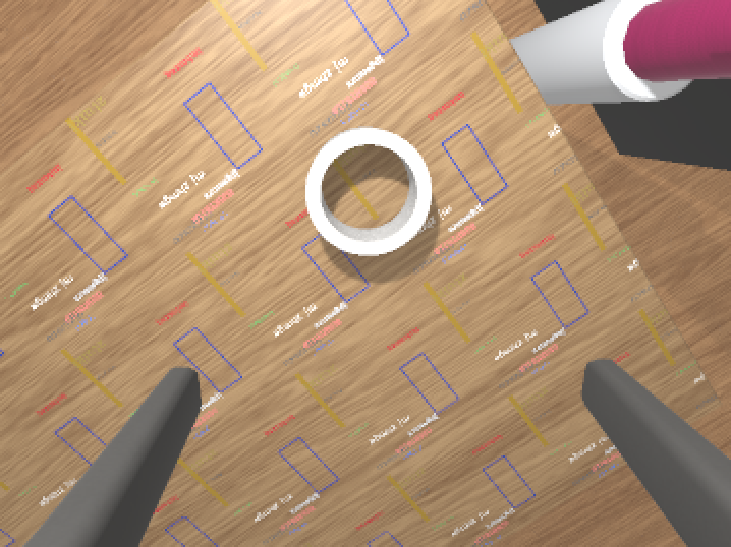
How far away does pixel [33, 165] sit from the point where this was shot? 43.2 centimetres
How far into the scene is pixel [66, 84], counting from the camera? 114.4 centimetres
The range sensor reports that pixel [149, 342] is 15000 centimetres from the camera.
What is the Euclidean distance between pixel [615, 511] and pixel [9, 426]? 165.2 centimetres
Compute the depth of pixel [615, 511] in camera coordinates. 157.8 centimetres
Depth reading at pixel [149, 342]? About 48.4 centimetres, going by the photo. Is 15000 centimetres a typo?
